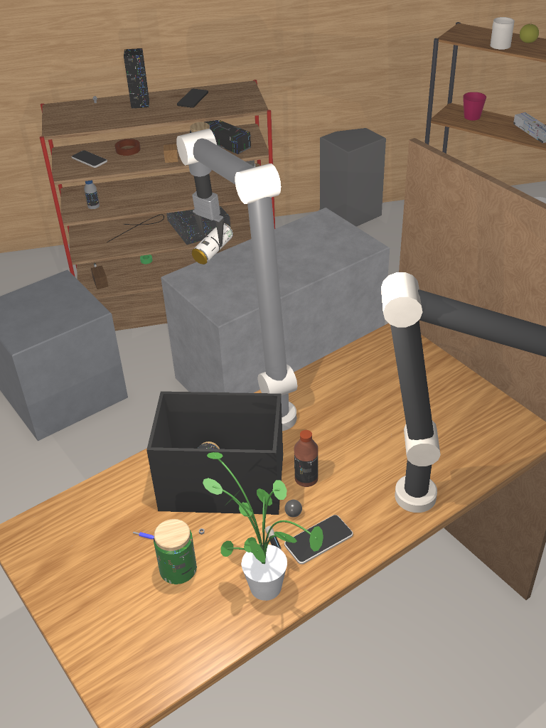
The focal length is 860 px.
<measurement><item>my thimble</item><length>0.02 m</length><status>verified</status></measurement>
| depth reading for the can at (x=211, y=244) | 2.4 m |
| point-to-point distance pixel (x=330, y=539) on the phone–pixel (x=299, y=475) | 0.2 m |
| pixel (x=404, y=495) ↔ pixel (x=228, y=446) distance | 0.5 m |
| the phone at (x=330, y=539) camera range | 2 m |
